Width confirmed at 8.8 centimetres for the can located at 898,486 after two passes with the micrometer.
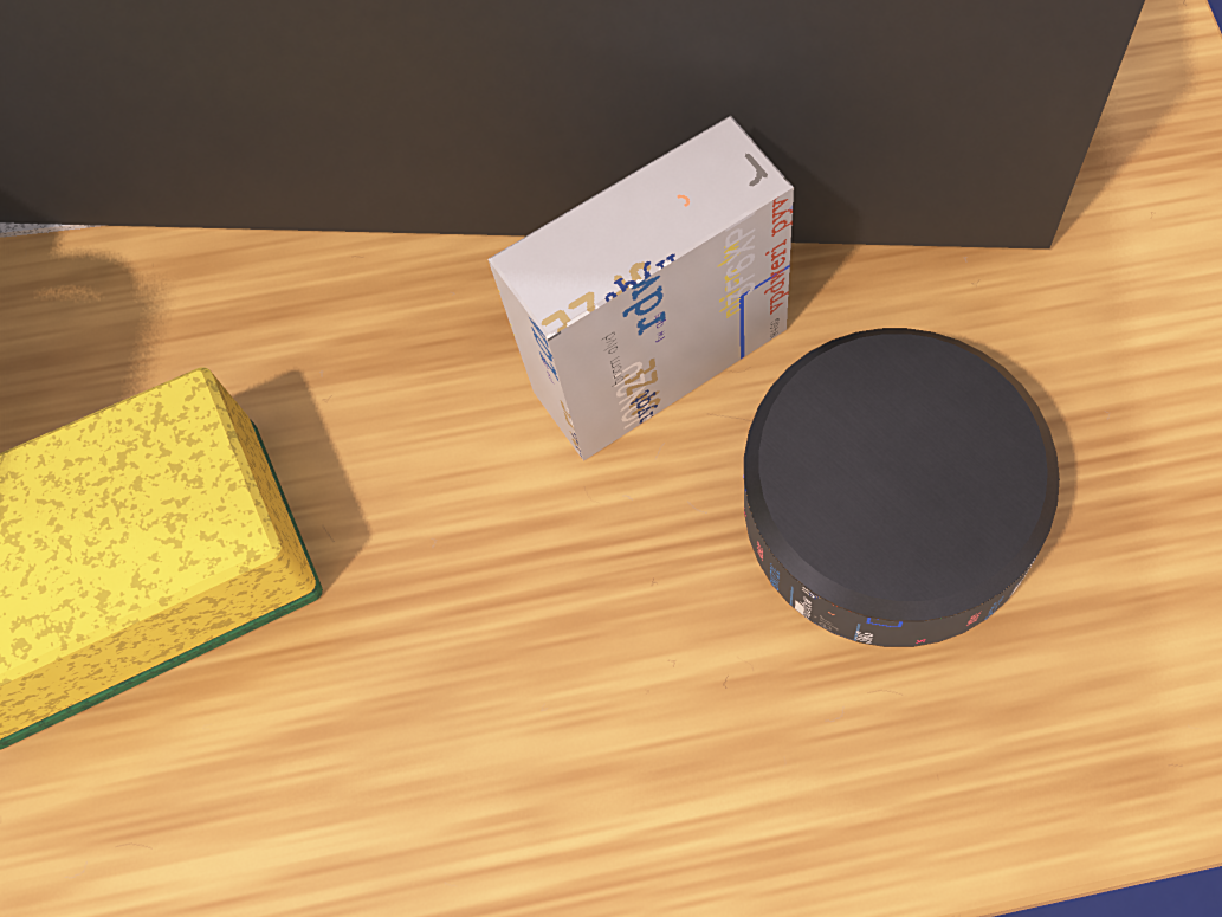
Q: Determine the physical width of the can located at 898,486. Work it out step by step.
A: True size ≈ 8.8 cm (as stated)
There's nothing to calculate: the width is 8.8 cm.
